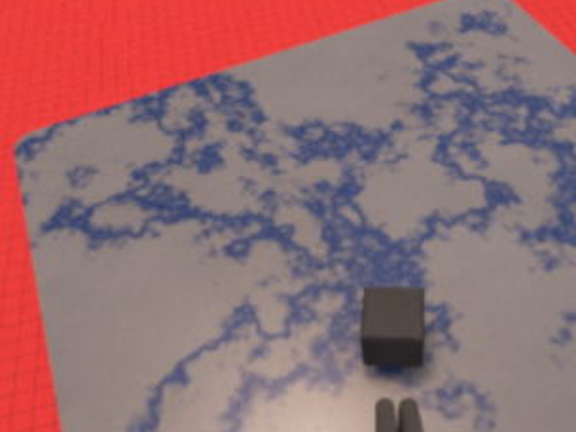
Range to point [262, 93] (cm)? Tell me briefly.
The z-distance from the camera to point [262, 93] is 45.6 cm.
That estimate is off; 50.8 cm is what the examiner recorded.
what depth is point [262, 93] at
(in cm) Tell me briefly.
Measured from the camera, point [262, 93] is 50.8 cm away.
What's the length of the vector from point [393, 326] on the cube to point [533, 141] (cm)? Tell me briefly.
Going straight from point [393, 326] on the cube to point [533, 141] covers 21 cm.
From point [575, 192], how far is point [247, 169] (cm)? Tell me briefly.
The straight-line distance between point [575, 192] and point [247, 169] is 23.9 cm.
